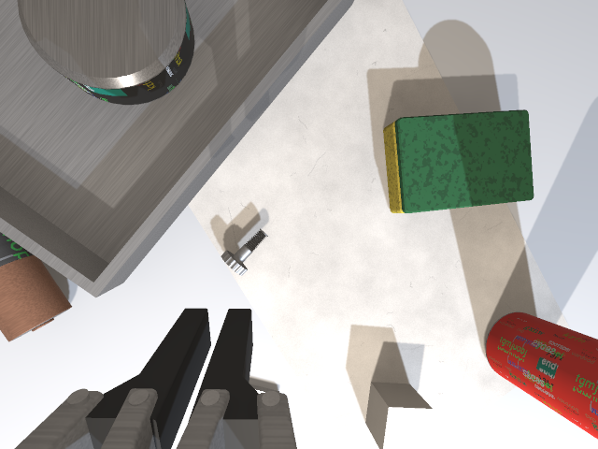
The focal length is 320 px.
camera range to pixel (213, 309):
0.221 metres.
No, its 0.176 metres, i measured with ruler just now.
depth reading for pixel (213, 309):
0.176 metres.
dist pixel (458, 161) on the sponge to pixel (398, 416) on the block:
0.139 metres.
